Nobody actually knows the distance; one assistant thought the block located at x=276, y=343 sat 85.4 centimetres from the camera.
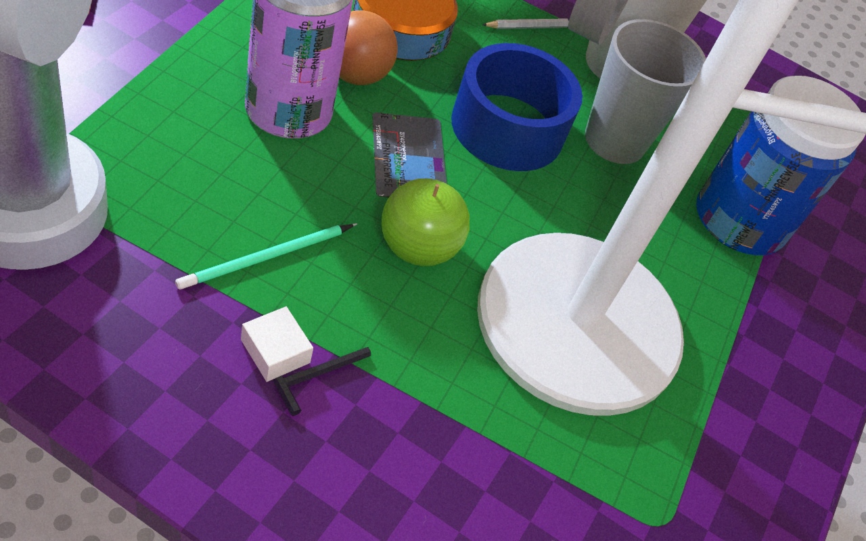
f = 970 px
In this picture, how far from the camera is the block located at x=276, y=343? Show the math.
True size ≈ 3.4 cm
Endpoints: (252, 358), (300, 328)
Apparent size = sqrt((300 - 252)^2 + (358 - 328)^2) = 57 px
Depth = focal length * true size / apparent size = 970 * 3.4 / 57 = 57.9 cm
